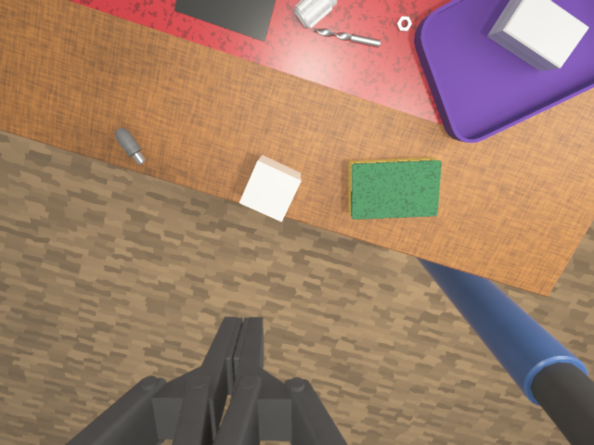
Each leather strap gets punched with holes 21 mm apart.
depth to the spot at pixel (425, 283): 1380 mm.
